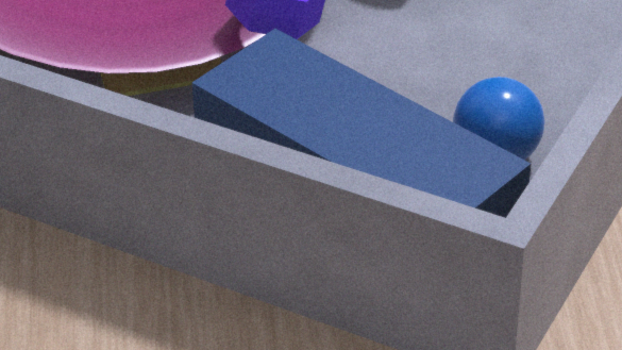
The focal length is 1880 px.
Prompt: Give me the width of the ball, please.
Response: 3.8 cm

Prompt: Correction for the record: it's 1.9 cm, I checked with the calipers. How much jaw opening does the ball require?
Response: 1.9 cm

